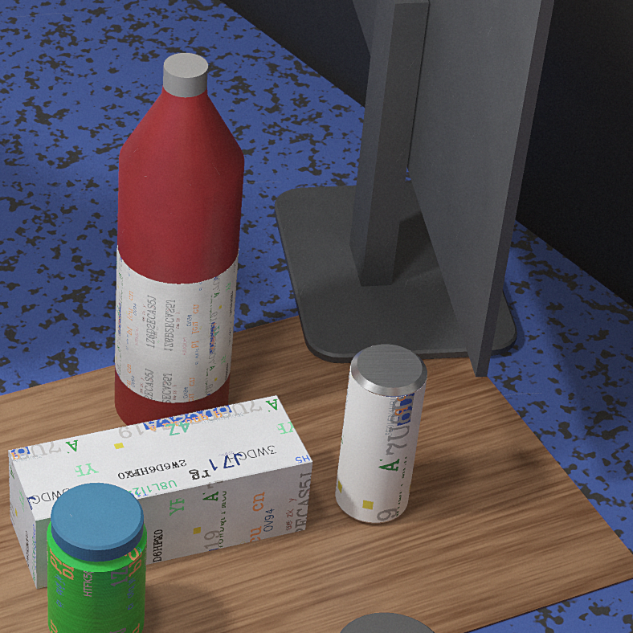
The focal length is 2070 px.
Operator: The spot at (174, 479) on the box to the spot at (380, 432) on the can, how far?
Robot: 0.15m
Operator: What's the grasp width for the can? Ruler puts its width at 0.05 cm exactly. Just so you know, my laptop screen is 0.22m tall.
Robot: That 0.05 cm doesn't fit this picture. I'd estimate 0.05m.
